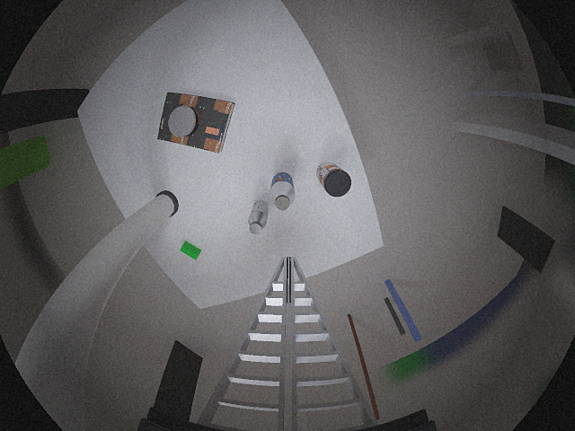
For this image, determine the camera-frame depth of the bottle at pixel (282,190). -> 41.3 cm.
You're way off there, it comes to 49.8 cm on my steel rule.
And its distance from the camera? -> 49.8 cm.
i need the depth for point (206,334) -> 245.3 cm.
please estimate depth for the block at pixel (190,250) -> 73.4 cm.
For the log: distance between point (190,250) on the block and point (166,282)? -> 177 cm.
